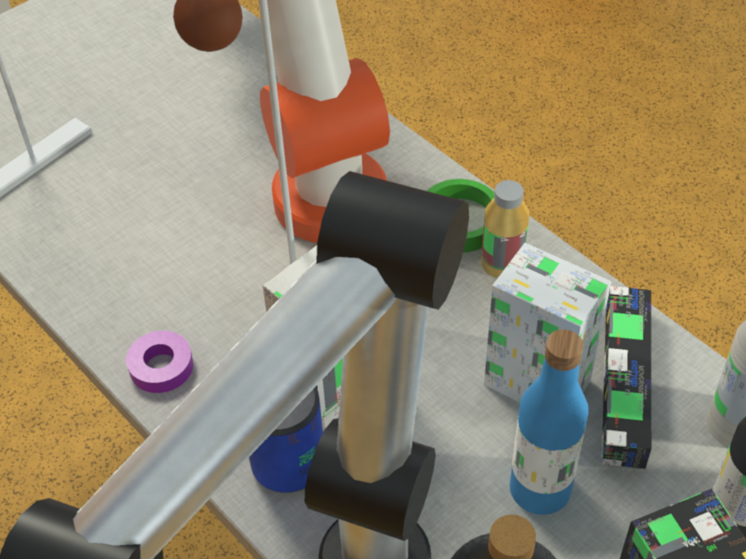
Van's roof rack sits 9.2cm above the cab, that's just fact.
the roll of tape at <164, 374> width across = 6.5cm
